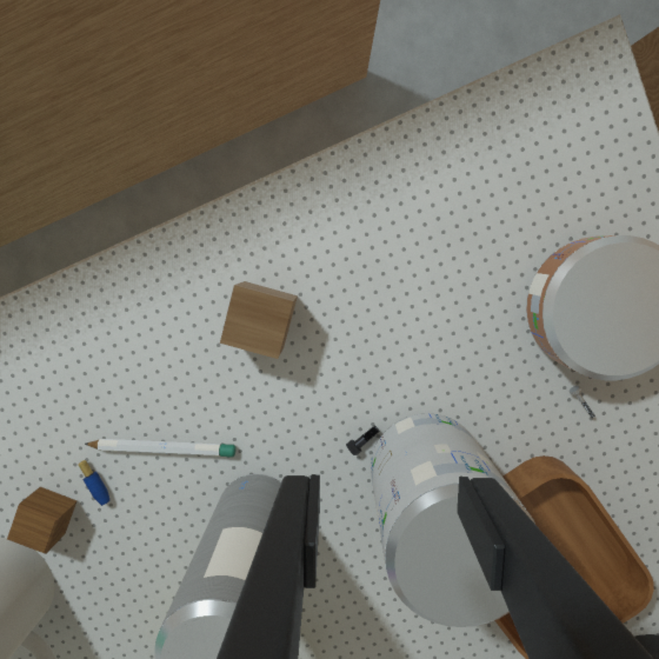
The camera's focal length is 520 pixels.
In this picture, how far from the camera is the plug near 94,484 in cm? 34.4 cm
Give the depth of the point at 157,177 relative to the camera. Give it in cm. 122.1 cm
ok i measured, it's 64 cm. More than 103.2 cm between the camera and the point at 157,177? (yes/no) no
